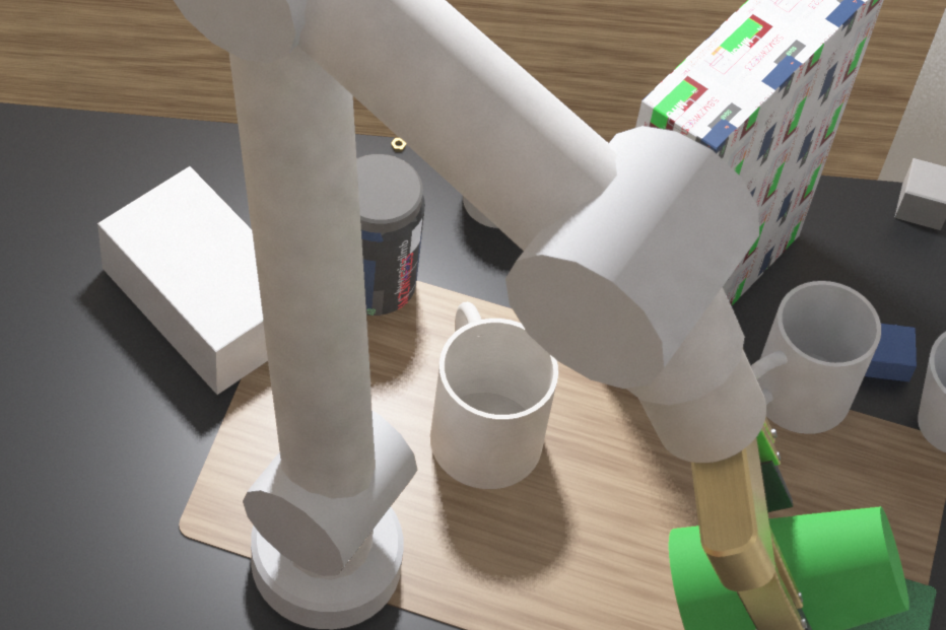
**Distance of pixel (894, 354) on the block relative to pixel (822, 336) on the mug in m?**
~0.05 m

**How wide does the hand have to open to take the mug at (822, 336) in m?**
~0.07 m

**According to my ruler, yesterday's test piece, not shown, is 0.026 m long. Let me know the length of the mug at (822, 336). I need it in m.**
~0.11 m

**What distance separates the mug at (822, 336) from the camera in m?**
~1.54 m

